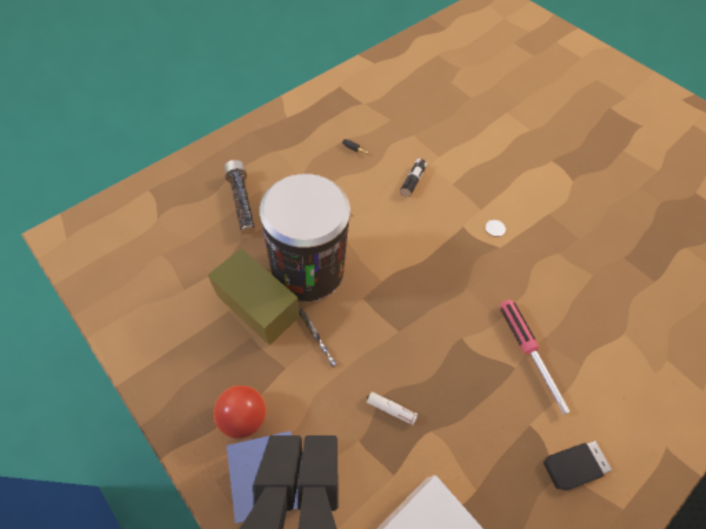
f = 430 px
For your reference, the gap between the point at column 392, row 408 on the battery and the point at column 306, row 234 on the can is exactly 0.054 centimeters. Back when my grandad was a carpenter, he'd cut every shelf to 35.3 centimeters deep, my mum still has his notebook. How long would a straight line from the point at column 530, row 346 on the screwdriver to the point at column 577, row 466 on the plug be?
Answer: 10.4 centimeters
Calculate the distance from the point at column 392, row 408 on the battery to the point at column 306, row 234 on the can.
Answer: Roughly 16.8 centimeters. The 0.054 centimeters figure must have the wrong number or unit.
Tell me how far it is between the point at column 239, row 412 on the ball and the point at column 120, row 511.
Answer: 104.3 centimeters
